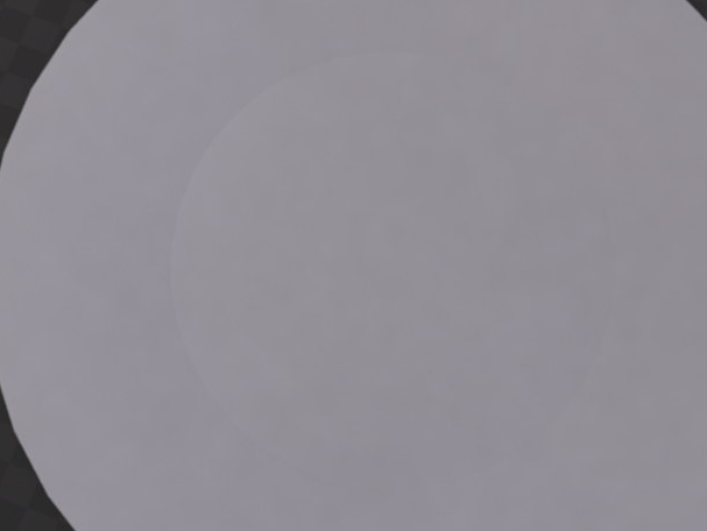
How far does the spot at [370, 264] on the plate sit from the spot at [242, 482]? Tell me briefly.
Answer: Roughly 7 cm.
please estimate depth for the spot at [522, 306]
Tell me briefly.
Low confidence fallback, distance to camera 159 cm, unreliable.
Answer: Close to 28 cm.
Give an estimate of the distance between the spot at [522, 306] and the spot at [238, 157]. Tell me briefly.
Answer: Close to 9 cm.
